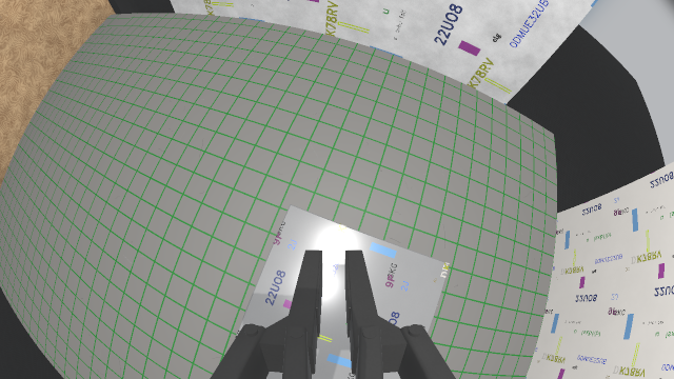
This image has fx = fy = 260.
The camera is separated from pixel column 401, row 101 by 0.294 metres.
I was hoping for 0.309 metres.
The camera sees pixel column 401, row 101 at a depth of 0.294 metres.
